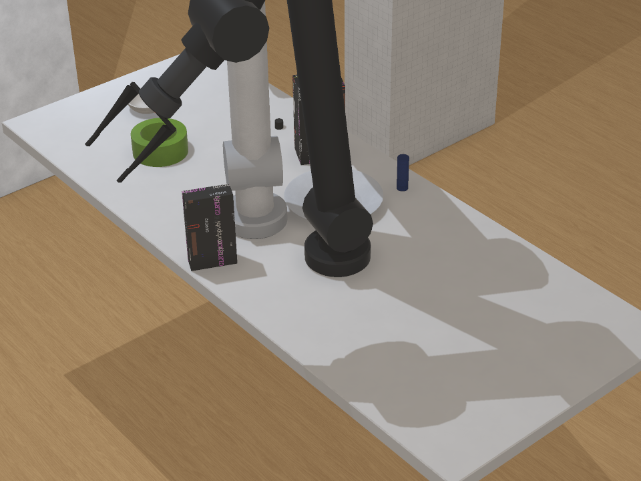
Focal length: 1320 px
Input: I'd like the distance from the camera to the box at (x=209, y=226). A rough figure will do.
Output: around 238 cm
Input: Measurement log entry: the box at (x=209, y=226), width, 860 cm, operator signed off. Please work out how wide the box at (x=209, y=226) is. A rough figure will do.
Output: That 860 cm doesn't fit this picture. I'd estimate 9 cm.
